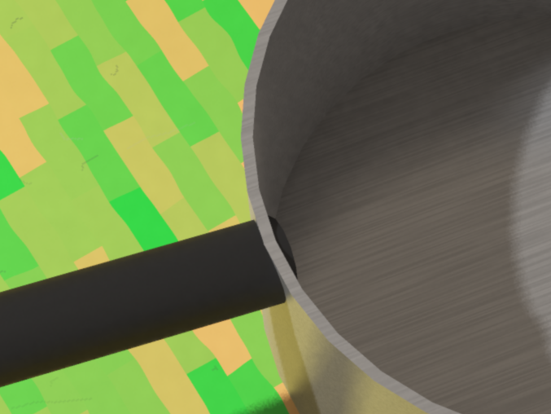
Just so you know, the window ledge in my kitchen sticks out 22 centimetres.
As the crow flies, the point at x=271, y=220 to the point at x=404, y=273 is 9.7 centimetres.
